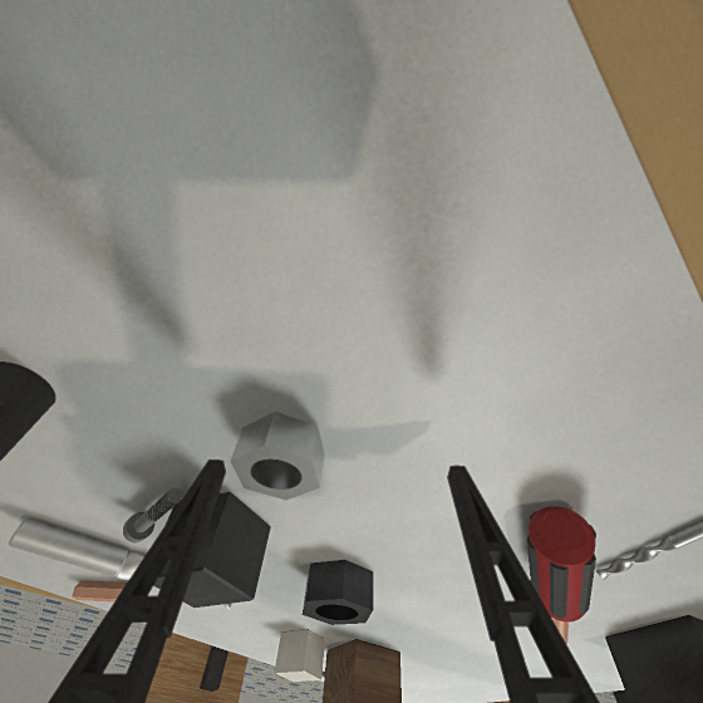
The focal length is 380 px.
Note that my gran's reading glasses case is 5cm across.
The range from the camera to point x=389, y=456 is 13.2cm.
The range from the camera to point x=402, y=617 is 22.8cm.
